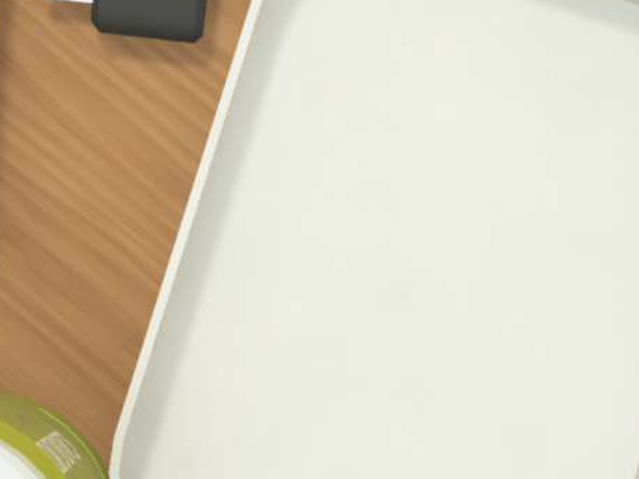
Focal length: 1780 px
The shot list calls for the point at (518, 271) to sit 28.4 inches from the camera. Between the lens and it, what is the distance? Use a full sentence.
The range from the camera to the point at (518, 271) is 21.7 inches.
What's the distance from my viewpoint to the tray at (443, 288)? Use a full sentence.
The distance between the lens and the tray at (443, 288) is 21.7 inches.
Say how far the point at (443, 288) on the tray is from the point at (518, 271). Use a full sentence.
The direct distance between the point at (443, 288) on the tray and the point at (518, 271) works out to 0.9 inches.
